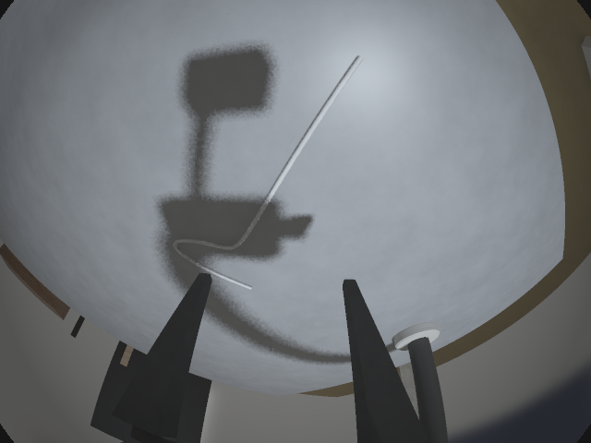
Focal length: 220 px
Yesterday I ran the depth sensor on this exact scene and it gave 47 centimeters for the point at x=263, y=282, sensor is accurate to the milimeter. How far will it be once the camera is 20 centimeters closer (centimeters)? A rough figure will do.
27
